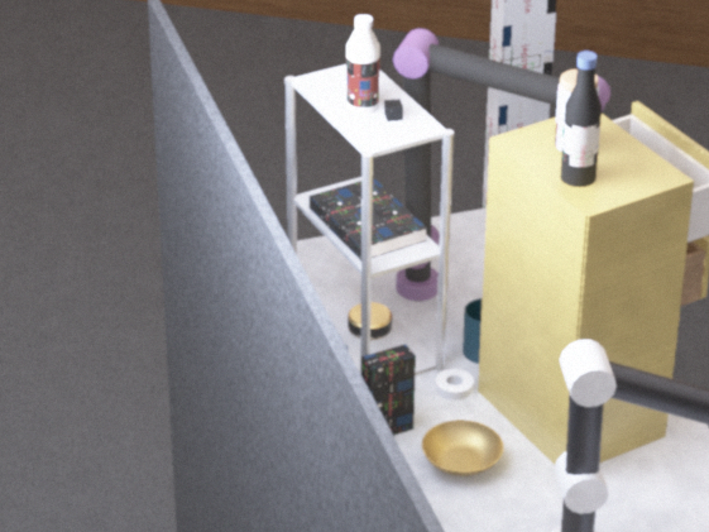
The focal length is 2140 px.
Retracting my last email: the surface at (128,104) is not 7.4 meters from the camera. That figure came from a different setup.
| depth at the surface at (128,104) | 6.3 meters |
